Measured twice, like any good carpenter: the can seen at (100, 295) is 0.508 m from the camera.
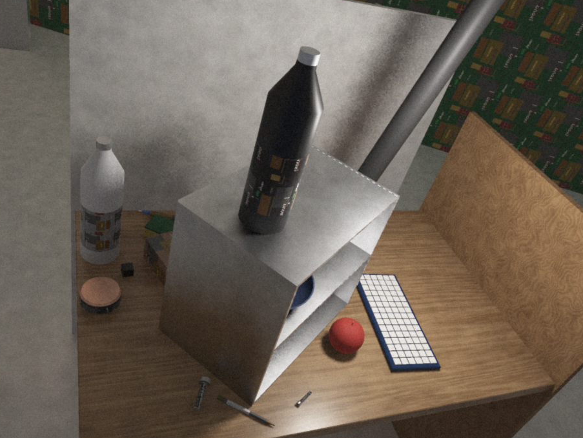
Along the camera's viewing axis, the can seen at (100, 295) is 0.508 m out.
